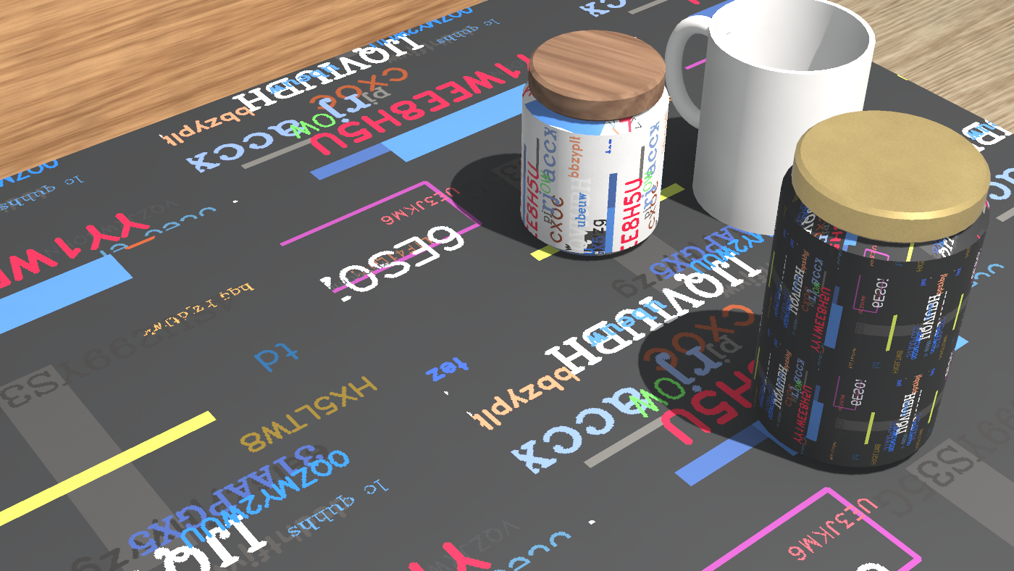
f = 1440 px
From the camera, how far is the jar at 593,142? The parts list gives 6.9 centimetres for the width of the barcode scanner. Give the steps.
True size ≈ 7.3 cm
Endpoints: (522, 141), (664, 144)
Size in the image = sqrt((664 - 522)^2 + (144 - 141)^2) = 142 px
Depth = focal length * true size / size in the image = 1440 * 7.3 / 142 = 74.0 cm
